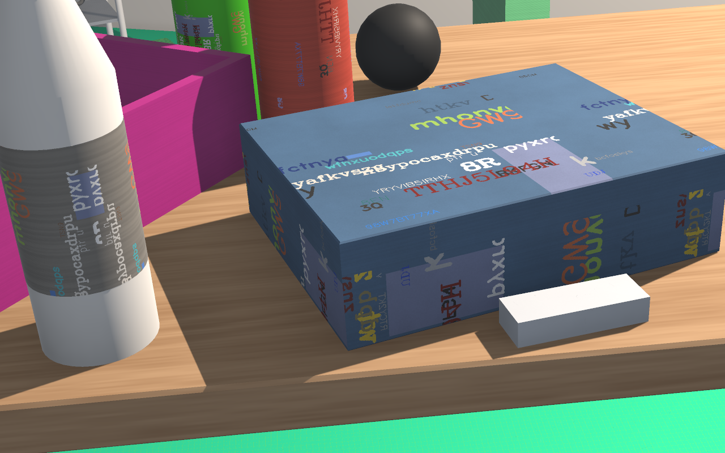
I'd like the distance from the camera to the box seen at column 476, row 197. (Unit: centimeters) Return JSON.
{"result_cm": 51.2}
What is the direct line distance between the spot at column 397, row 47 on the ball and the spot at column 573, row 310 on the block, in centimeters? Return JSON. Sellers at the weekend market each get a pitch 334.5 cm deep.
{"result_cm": 35.5}
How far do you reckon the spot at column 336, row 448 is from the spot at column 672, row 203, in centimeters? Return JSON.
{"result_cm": 129.4}
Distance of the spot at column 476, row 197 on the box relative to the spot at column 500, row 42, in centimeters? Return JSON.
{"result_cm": 46.2}
